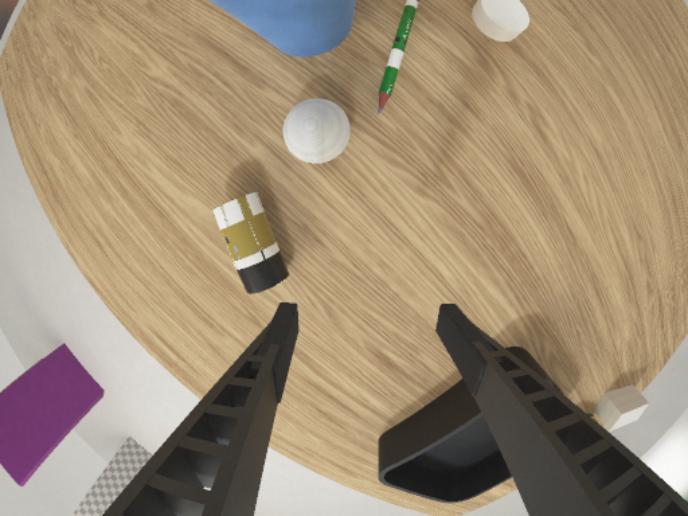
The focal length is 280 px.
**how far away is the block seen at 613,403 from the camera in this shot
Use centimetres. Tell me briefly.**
19.7 cm, roughly.

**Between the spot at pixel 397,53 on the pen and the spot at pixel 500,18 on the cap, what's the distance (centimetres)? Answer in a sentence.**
It comes to 8.2 cm.

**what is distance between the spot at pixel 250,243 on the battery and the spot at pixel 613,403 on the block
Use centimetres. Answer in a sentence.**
It's about 45.4 cm.

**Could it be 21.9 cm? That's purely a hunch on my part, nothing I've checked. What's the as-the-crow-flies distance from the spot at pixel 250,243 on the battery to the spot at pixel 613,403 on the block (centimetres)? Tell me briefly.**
About 45.4 cm.

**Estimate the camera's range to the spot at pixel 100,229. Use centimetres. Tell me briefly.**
20.6 cm from the camera.

